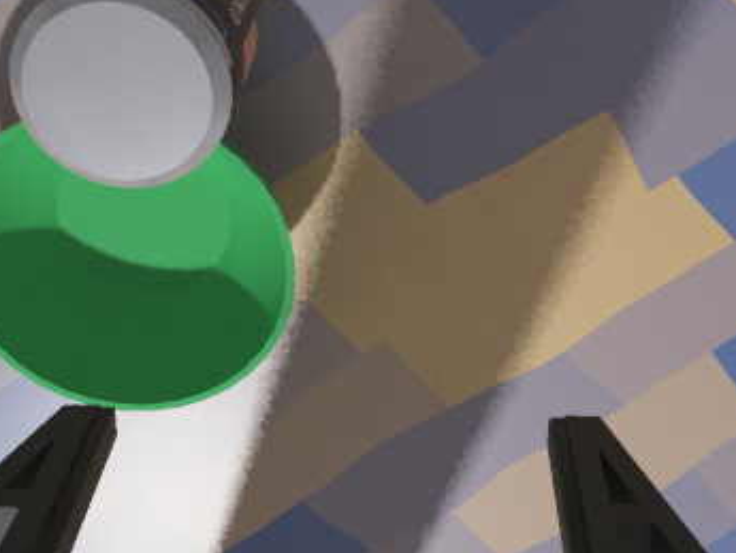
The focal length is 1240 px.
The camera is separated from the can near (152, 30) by 28.3 centimeters.
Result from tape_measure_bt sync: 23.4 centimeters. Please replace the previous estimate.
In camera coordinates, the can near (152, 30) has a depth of 23.4 centimeters.
